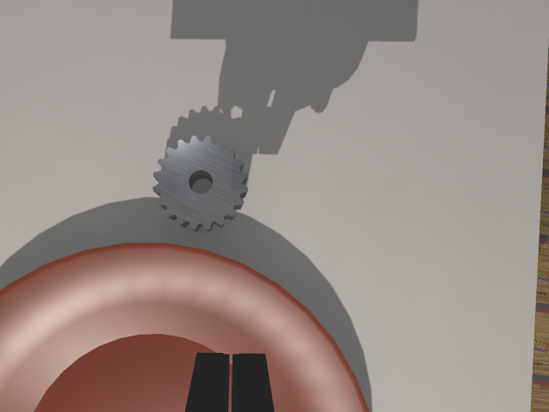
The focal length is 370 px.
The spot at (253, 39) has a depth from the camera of 8.5 in.
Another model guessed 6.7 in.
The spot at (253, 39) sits 8.5 in from the camera.
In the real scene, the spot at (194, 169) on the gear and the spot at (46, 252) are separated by 3.7 in, point to point.
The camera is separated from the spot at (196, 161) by 7.1 in.
